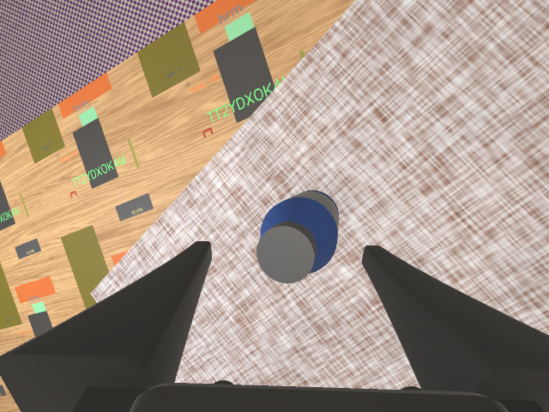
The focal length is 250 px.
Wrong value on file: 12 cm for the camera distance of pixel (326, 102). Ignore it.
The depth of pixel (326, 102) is 23.1 cm.
